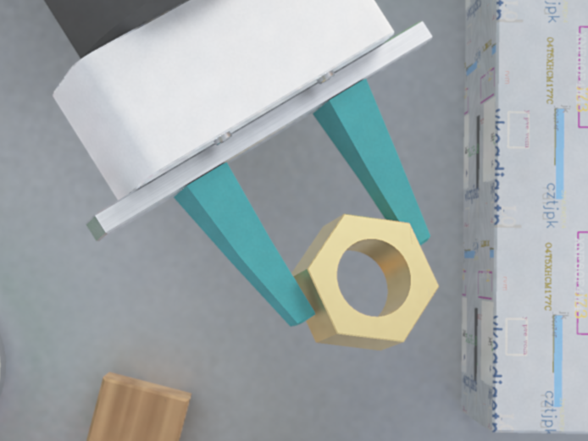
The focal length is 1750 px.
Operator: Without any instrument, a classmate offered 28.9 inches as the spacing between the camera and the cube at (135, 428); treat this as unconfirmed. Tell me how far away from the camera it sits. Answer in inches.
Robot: 22.2
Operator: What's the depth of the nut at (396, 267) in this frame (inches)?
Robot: 18.6
